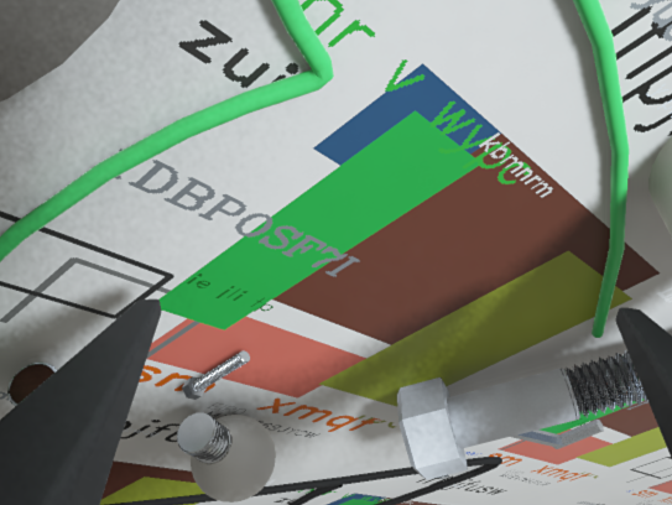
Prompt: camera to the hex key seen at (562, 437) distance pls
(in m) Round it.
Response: 0.33 meters

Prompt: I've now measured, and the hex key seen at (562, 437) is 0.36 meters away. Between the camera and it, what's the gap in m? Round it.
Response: 0.36 meters

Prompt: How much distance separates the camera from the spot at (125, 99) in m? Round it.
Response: 0.13 meters

